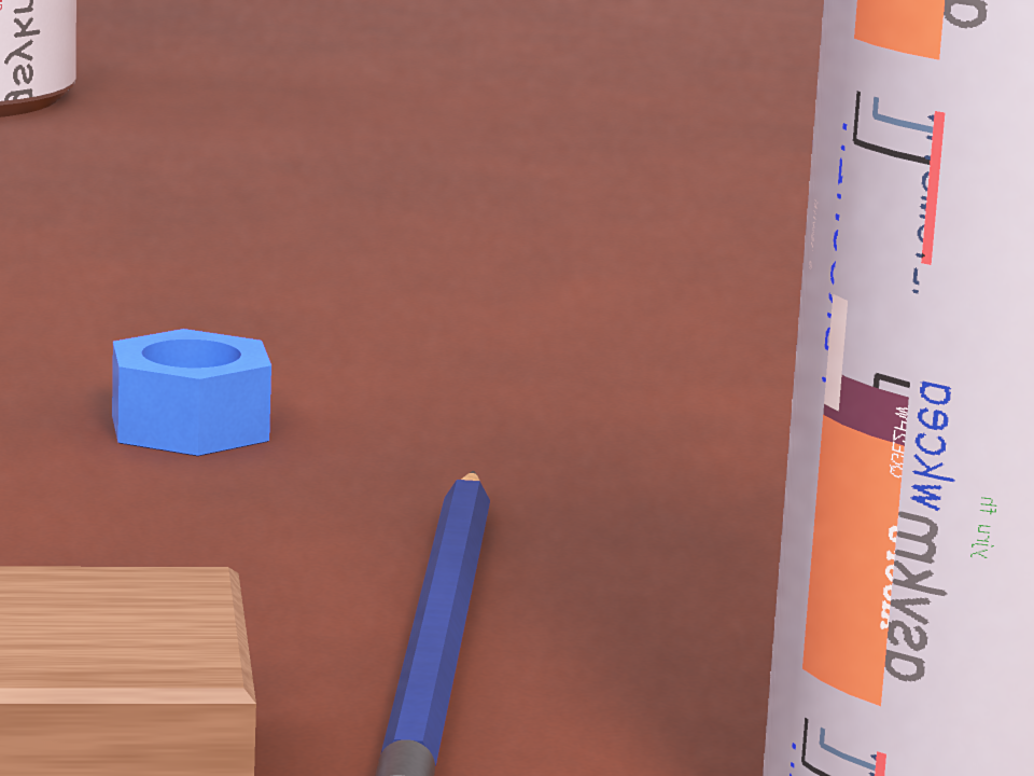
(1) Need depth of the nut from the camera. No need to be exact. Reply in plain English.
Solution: The nut sits about 53cm away.
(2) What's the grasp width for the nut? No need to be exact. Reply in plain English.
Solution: 3cm or so.
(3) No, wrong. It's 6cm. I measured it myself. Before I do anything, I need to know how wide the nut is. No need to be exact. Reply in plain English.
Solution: I'll go with the given 6cm.
